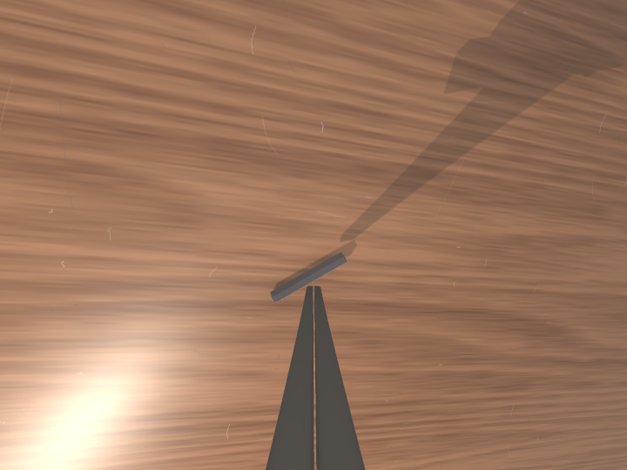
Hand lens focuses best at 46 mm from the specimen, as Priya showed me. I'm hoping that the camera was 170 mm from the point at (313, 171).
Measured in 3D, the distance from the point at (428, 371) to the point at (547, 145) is 203 mm.
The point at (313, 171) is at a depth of 148 mm.
